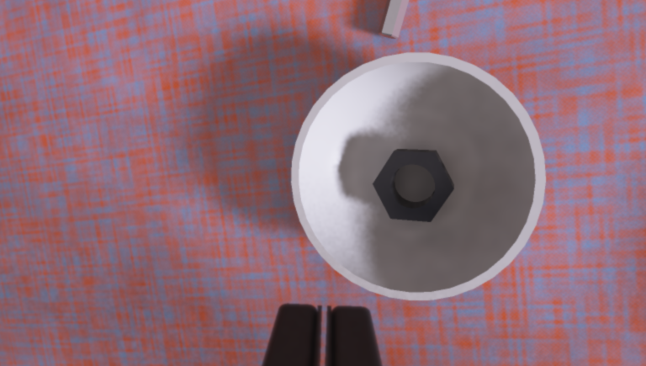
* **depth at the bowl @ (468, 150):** 17 centimetres
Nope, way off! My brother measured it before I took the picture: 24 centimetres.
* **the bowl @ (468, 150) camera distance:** 24 centimetres
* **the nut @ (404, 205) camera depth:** 24 centimetres
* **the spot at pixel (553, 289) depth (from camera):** 24 centimetres
